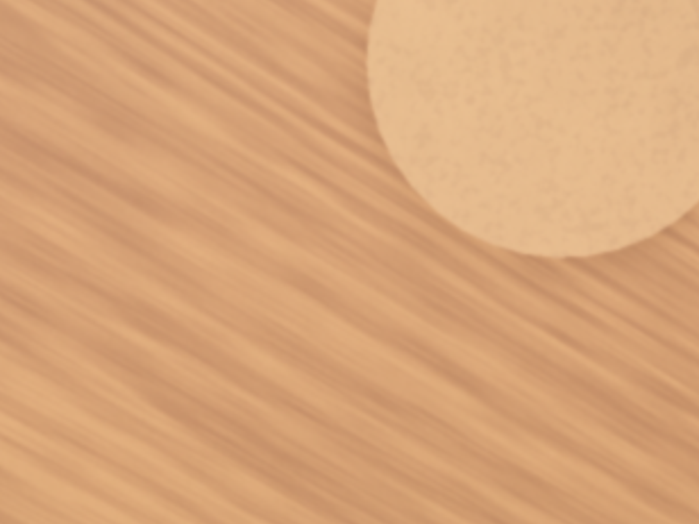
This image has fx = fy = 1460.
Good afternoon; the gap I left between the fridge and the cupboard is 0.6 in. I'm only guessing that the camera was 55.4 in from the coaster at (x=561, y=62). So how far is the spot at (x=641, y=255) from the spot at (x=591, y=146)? 1.2 in
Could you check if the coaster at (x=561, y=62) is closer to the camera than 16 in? yes
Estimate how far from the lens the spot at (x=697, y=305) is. 14.1 in
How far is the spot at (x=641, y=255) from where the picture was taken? 14.1 in
